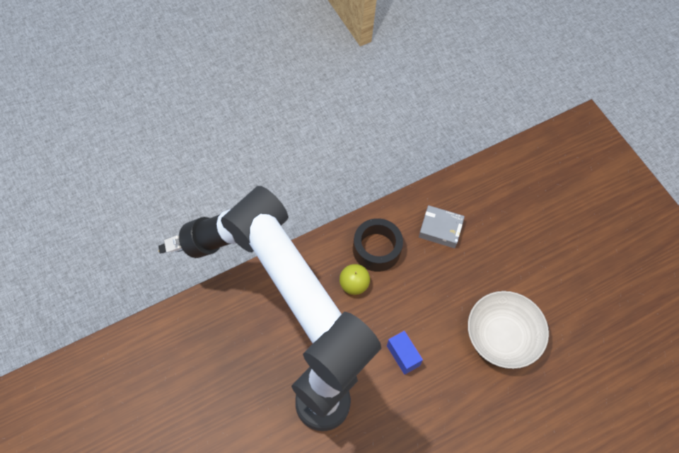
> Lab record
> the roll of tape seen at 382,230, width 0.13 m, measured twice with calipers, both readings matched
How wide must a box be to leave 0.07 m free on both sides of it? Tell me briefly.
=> It works out to 0.27 m.
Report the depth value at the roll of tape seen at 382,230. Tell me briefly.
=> The depth is 2.17 m.
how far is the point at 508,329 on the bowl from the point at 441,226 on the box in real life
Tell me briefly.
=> 0.32 m
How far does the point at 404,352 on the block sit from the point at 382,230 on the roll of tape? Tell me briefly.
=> It comes to 0.35 m.
